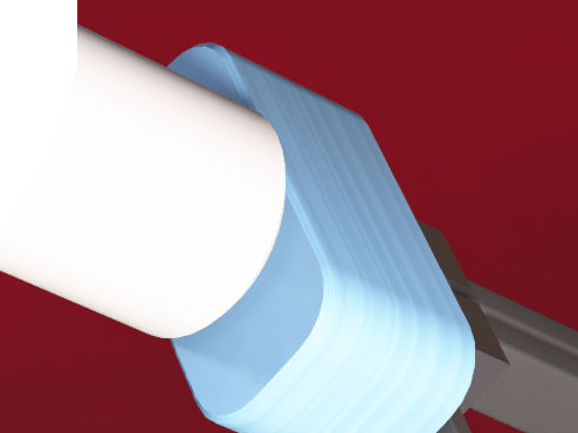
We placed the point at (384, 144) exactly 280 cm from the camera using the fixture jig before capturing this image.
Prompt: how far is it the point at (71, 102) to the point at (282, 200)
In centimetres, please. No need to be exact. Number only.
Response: 6

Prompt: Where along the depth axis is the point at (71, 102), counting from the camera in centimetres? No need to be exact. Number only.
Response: 76

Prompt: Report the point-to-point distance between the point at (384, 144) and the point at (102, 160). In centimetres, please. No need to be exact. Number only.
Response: 204

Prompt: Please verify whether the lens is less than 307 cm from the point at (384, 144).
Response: yes

